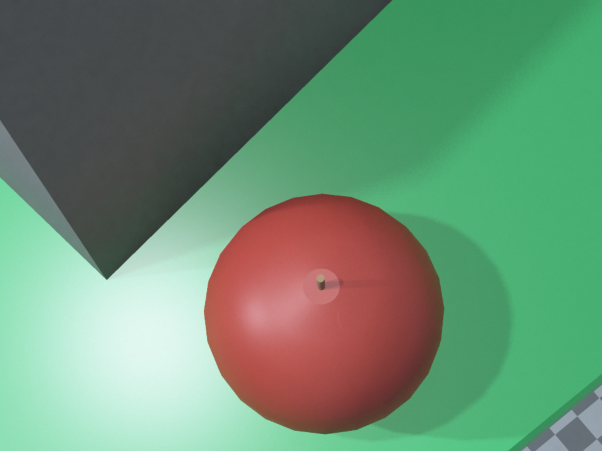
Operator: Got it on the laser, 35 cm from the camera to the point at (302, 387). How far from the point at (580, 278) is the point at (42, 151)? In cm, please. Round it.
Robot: 16 cm
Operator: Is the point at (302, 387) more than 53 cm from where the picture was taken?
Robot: no
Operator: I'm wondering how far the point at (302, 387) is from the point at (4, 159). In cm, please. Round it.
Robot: 9 cm
